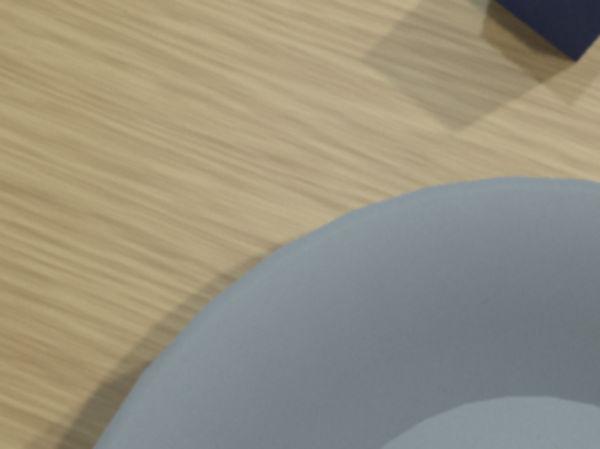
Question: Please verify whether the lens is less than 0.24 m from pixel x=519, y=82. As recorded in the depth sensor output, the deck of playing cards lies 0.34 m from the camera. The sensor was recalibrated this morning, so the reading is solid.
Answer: Yes.

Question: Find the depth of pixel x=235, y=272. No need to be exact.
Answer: 0.17 m.

